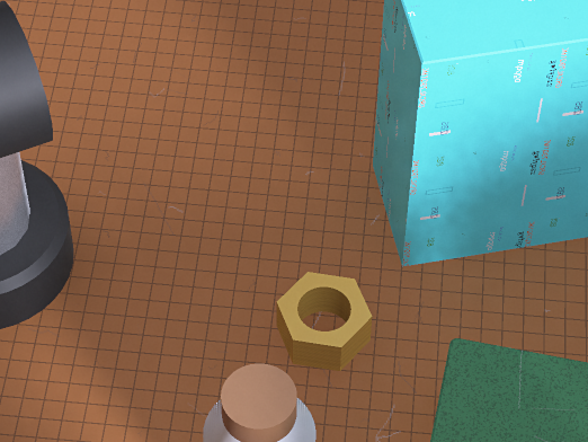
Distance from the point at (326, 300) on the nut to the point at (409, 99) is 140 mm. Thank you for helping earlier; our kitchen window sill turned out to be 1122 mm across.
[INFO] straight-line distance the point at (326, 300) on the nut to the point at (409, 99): 140 mm
